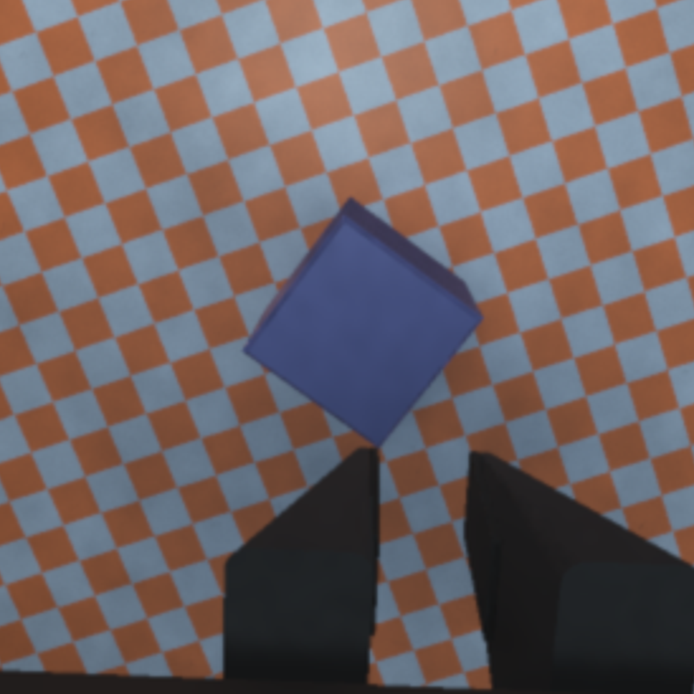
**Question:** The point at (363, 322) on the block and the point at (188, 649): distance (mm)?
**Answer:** 159

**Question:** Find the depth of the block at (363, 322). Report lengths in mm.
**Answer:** 209

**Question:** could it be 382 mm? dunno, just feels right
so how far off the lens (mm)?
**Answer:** 209

